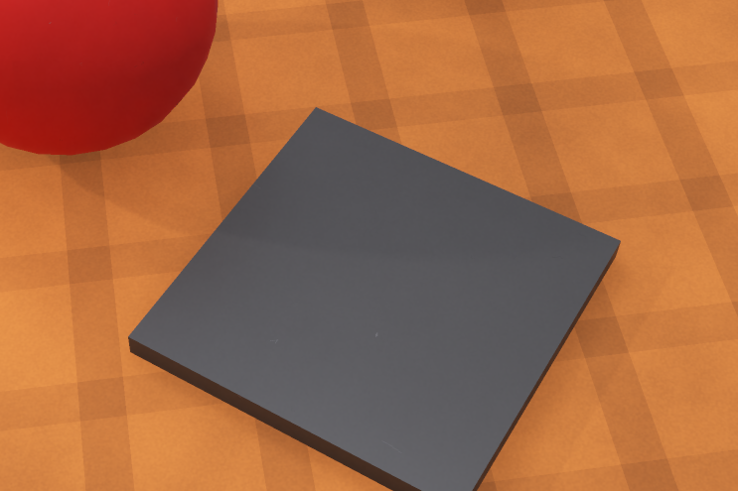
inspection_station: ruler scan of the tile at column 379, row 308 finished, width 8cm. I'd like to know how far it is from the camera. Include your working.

Physical span ≈ 8.0 cm (as stated)
Endpoints: (225, 217), (539, 383)
Apparent span = √((539 - 225)² + (383 - 217)²) = 355 px
Focal length ≈ 1380 px
Depth = focal length × physical span / apparent span = 1380 × 8.0 / 355 = 31.1 cm
